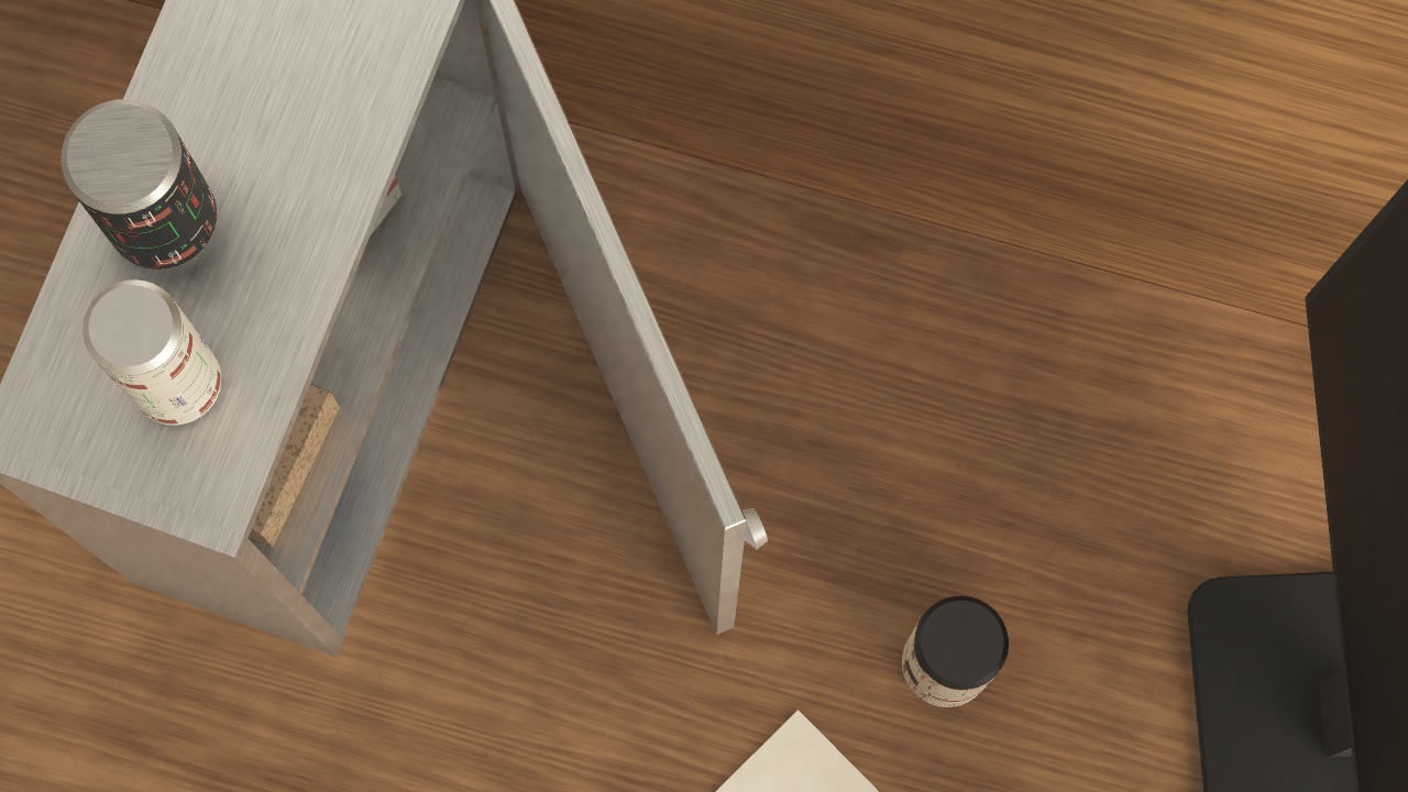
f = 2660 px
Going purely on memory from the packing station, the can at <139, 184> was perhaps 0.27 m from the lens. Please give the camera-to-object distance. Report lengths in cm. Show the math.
Real span ≈ 6.4 cm
Endpoints: (93, 219), (186, 149)
Span in the image = √((186 - 93)² + (219 - 149)²) = 116 px
Depth = focal length × real span / span in the image = 2660 × 6.4 / 116 = 146.8 cm
